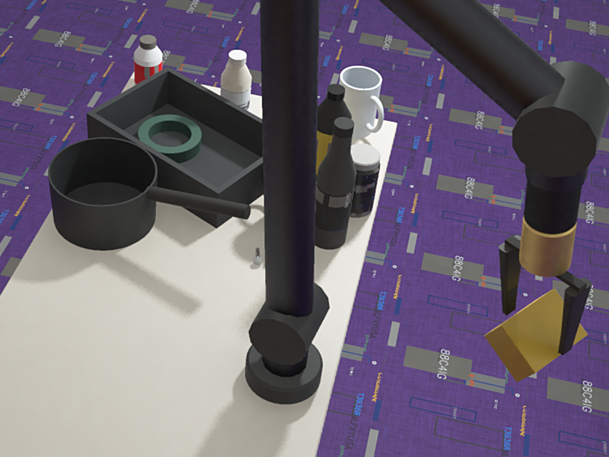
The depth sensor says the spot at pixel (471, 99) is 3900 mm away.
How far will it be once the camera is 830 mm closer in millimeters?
3070 mm
